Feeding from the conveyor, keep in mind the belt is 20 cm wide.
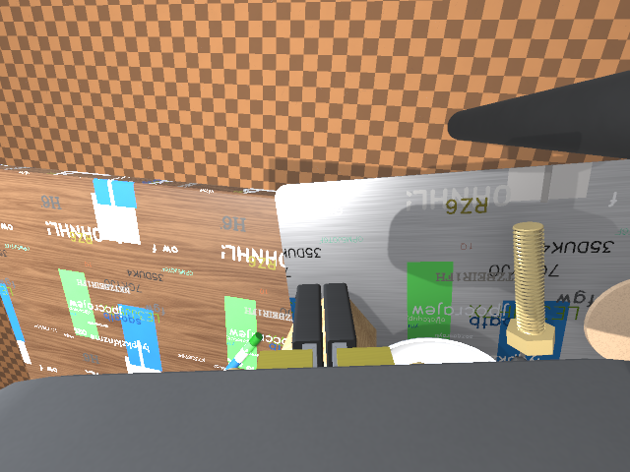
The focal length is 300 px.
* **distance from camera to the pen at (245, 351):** 33.2 cm
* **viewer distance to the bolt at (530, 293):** 23.4 cm
